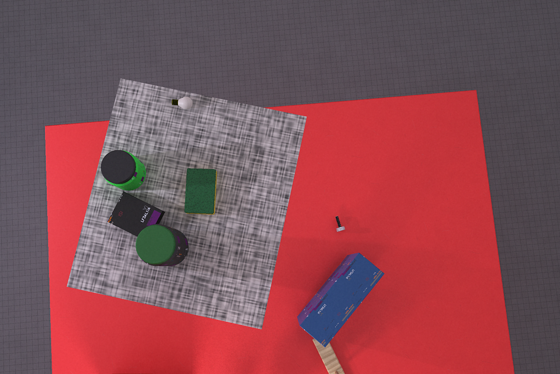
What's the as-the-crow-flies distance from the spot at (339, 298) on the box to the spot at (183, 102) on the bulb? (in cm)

54.9 cm or so.

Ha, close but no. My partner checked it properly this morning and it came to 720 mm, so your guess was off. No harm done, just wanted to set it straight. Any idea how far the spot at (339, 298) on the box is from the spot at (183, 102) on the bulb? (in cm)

It's 72 cm, as stated.

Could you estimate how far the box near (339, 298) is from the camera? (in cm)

The camera is 138.2 cm from the box near (339, 298).

